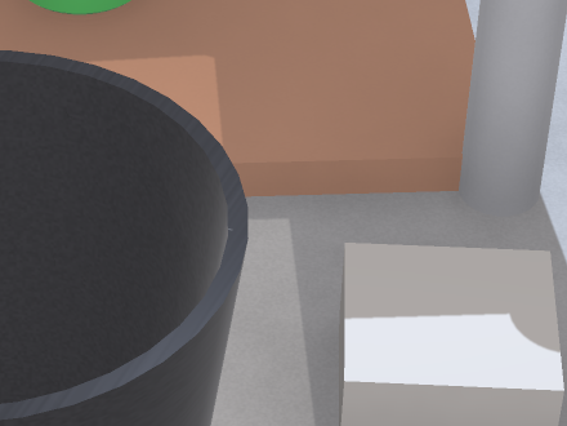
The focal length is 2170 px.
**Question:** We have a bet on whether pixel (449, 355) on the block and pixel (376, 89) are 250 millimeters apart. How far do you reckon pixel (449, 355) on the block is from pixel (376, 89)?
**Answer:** roughly 98 millimeters

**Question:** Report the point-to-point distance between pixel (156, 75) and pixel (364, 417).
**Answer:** roughly 116 millimeters

